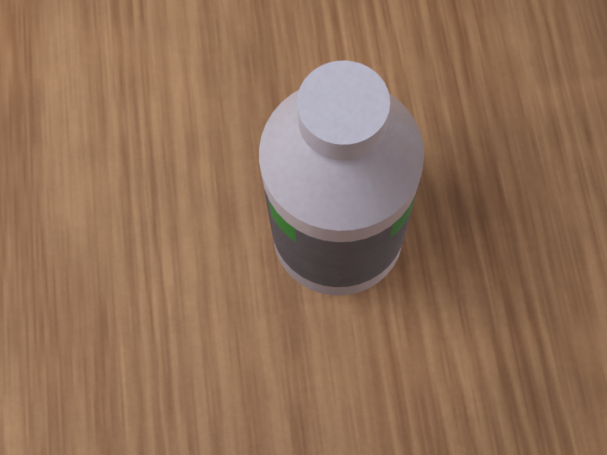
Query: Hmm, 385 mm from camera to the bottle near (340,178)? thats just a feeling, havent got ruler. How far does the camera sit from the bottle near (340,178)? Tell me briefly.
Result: Somewhere near 304 mm.
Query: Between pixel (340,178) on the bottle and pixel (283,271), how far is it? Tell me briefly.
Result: Somewhere around 115 mm.
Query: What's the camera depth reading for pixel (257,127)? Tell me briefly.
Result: It's 434 mm away.
